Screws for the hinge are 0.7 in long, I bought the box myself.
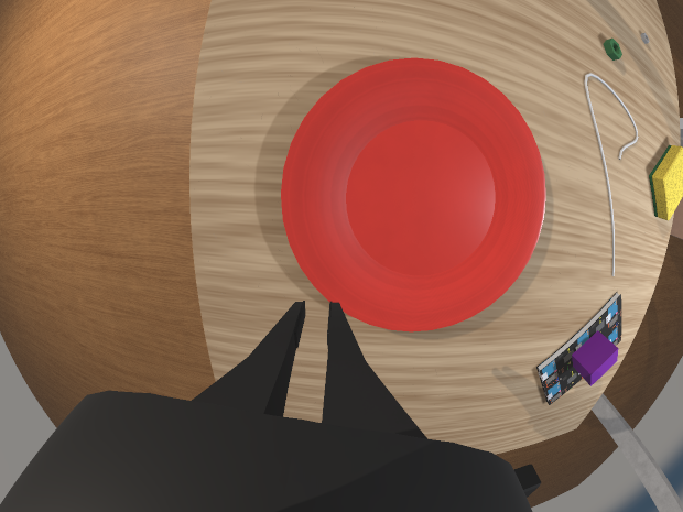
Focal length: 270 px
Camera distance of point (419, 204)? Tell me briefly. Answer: The depth is 8.8 in.
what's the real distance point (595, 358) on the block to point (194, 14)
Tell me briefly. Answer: 55.8 in
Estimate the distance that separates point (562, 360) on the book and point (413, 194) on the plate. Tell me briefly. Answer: 13 in or so.
